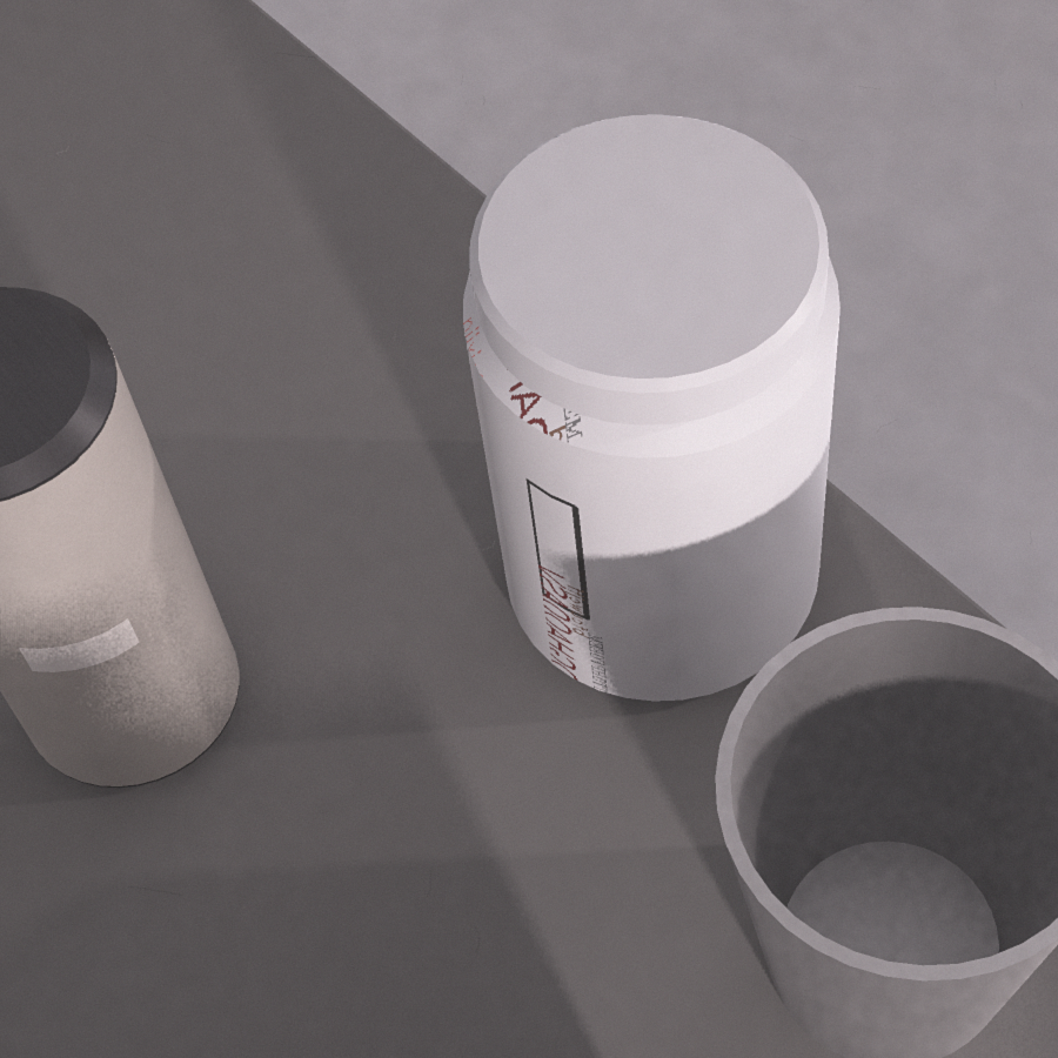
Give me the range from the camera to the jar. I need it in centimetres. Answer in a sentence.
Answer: The jar is at a depth of 41.2 cm.
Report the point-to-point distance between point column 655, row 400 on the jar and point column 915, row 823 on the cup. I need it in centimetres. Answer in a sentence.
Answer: The distance from point column 655, row 400 on the jar to point column 915, row 823 on the cup is 13.5 cm.
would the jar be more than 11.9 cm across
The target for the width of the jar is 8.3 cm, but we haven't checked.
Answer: No
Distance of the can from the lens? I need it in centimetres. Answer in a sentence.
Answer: The depth of the can is 42.9 cm.
